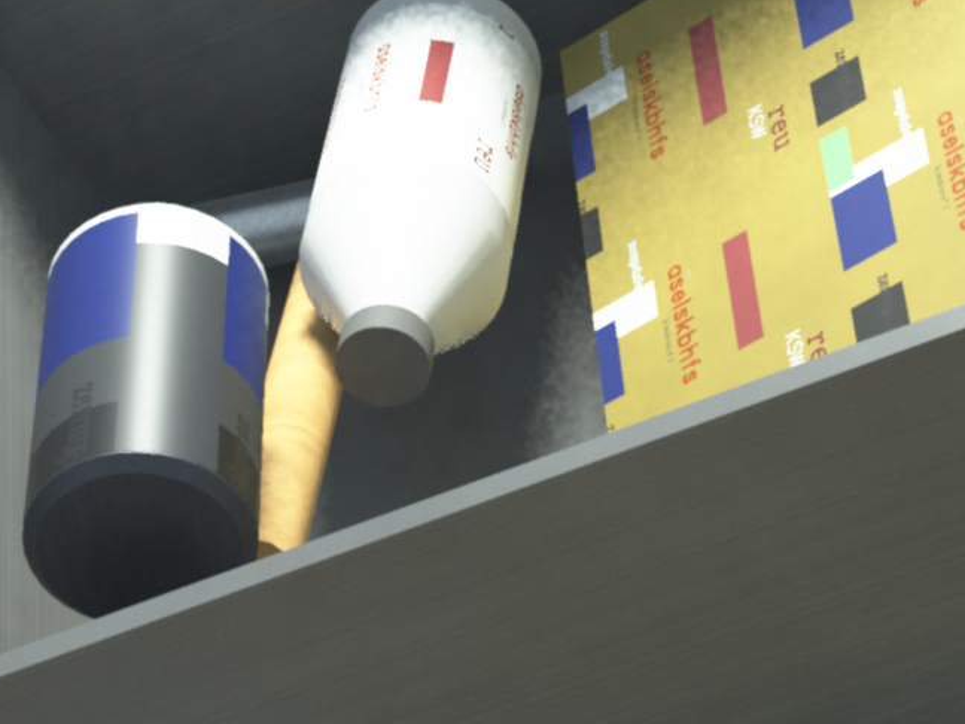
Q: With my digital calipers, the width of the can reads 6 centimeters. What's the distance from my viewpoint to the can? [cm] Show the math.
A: Physical size = 6.0 cm (from the question)
Edges: (35, 407), (262, 416)
Apparent size = √((262 − 35)² + (416 − 407)²) = 227 px
Focal length ≈ 4300 px
Distance from the camera = focal length × physical size / apparent size = 4300 × 6.0 / 227 = 113.7 cm
